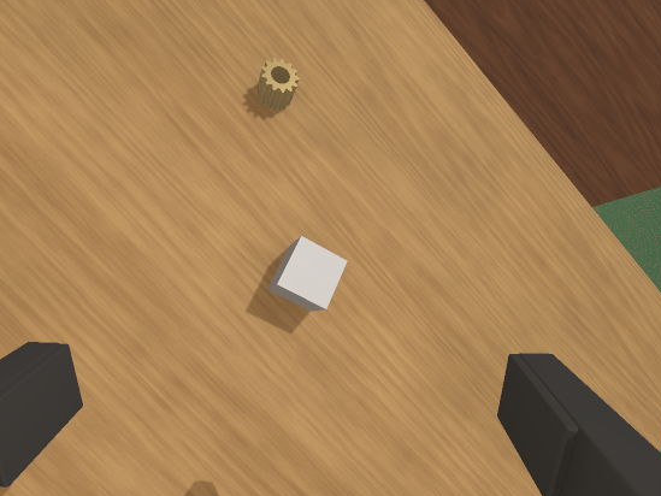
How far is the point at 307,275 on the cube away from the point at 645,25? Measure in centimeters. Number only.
59.3
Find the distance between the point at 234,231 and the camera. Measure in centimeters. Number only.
20.9
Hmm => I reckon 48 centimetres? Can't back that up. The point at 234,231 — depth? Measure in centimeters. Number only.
20.9
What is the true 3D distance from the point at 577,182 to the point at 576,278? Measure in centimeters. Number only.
48.3
